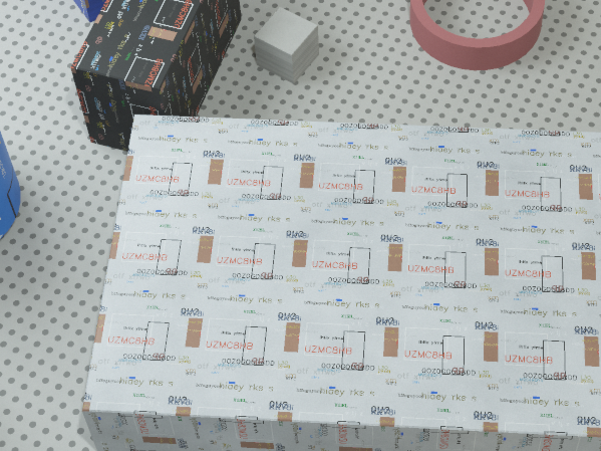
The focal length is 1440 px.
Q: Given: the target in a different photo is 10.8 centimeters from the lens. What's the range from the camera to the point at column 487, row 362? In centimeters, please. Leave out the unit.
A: 79.4
